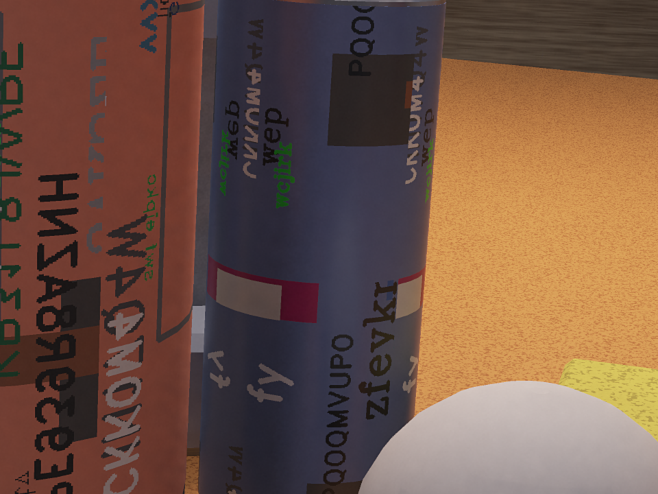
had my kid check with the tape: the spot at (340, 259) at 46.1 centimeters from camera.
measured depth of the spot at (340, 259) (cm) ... 46.1
